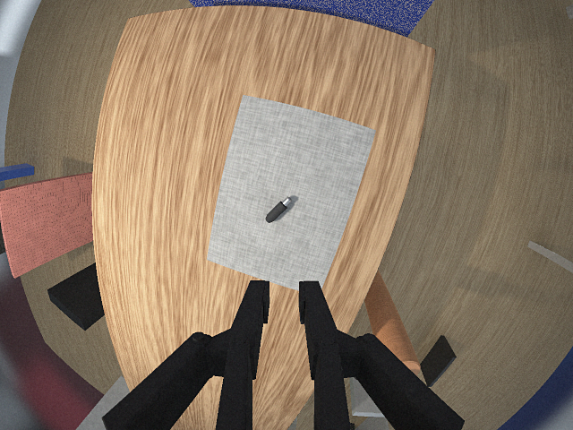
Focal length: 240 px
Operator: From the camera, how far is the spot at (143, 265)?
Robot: Around 443 mm.
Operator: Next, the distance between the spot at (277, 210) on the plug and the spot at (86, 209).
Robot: Around 1501 mm.
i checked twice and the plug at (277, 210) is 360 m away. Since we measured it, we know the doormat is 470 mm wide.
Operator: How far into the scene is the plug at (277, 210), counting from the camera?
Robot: That 360 m doesn't fit this picture. I'd estimate 358 mm.
